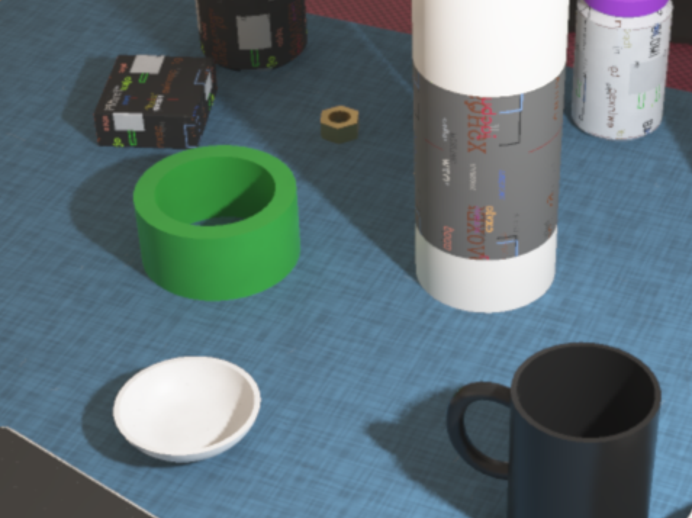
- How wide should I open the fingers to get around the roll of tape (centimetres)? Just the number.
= 9.8
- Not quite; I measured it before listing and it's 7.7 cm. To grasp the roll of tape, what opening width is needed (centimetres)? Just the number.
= 7.7
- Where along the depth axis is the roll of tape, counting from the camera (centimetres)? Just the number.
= 80.8
